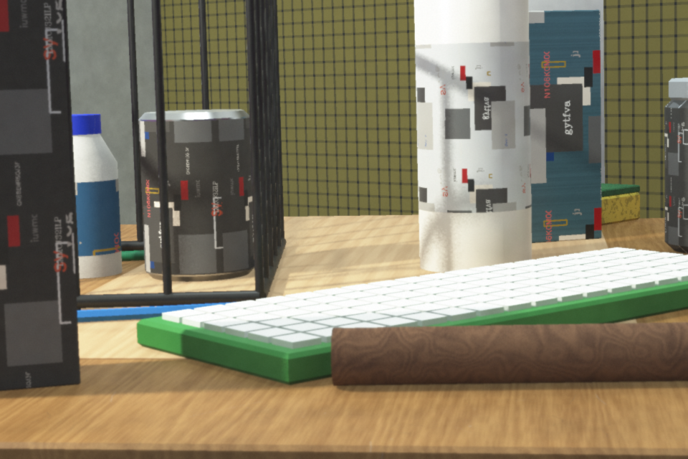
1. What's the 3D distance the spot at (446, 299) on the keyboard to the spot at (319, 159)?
3324 mm
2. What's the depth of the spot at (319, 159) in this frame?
4072 mm
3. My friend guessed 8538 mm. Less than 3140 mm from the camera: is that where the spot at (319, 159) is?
No
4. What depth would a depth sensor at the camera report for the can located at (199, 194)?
953 mm
